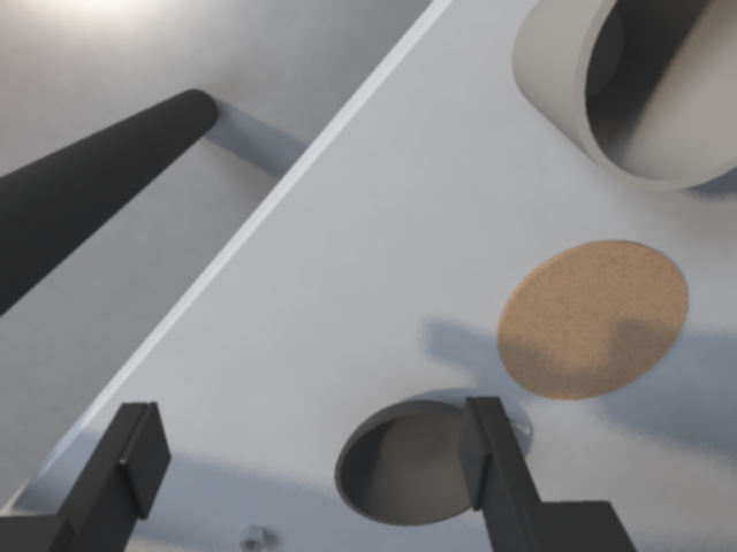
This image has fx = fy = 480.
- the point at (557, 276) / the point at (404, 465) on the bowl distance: 147 mm
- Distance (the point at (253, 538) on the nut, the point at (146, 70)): 972 mm
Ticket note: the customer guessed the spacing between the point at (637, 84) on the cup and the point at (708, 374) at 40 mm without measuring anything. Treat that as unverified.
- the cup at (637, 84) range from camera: 179 mm
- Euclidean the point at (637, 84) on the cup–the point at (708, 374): 191 mm
